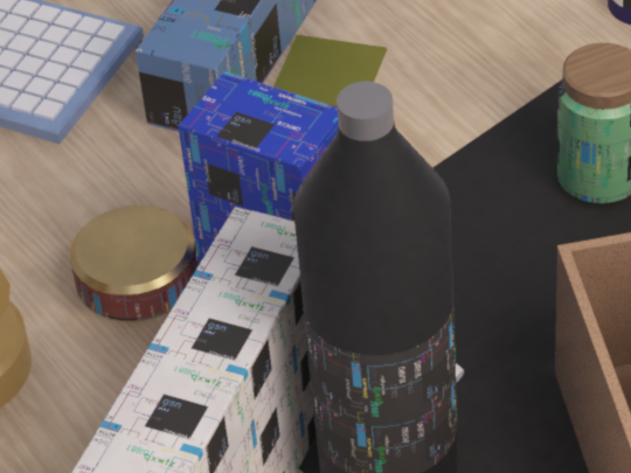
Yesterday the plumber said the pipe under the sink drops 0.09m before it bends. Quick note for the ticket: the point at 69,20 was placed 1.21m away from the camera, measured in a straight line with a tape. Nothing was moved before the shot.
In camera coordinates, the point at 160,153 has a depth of 1.15m.
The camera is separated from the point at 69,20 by 1.21m.
